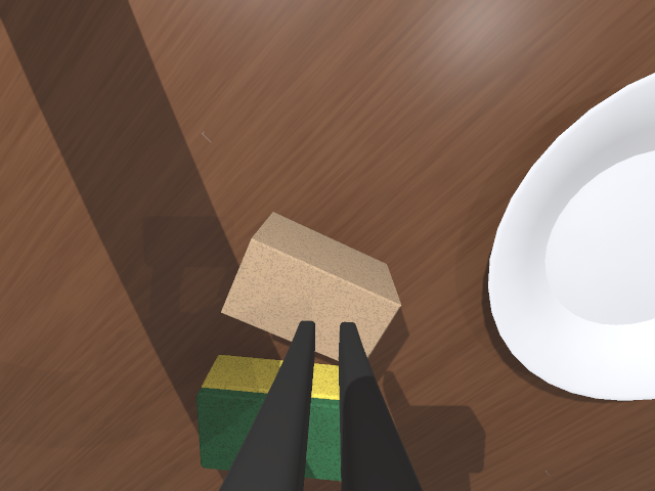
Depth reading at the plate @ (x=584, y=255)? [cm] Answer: It's 17.4 centimeters away.
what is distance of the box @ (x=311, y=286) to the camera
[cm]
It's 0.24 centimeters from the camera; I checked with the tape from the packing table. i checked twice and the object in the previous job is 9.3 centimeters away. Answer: Roughly 13.7 centimeters. The 0.24 centimeters figure must have the wrong number or unit.
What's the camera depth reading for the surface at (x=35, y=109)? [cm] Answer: Close to 16.2 centimeters.
